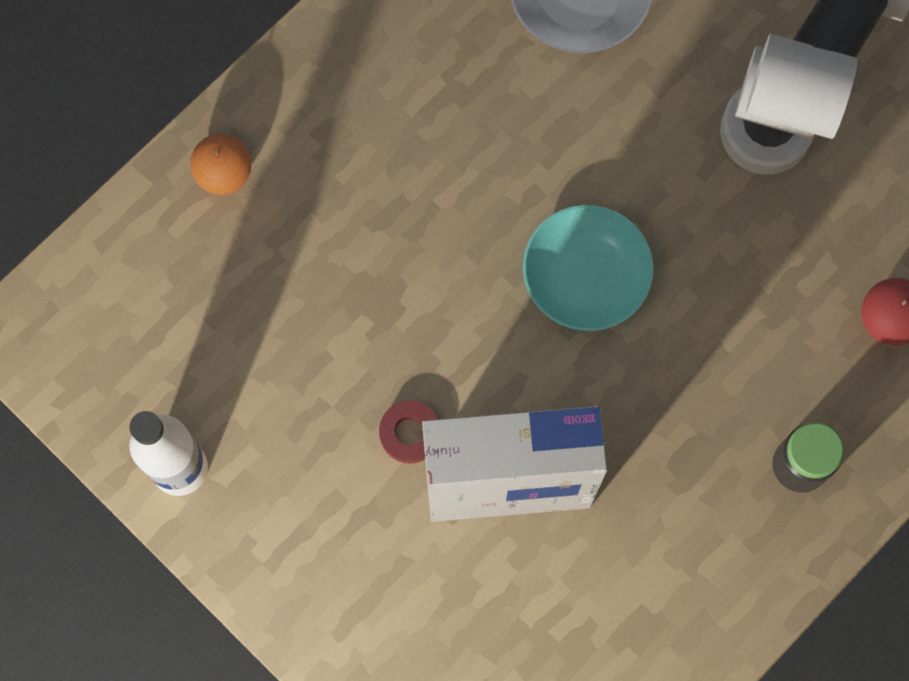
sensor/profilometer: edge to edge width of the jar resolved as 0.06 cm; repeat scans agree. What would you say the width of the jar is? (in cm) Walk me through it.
0.06 cm can't be right, so I'll go by the picture.
Distance ≈ 195.7 cm
Edges: (787, 436), (829, 477)
Size in pixels = sqrt((829 - 787)^2 + (477 - 436)^2) = 59 px
Focal length ≈ 1940 px
Real size = distance * size in pixels / focal length = 195.7 * 59 / 1940 = 6.0 cm
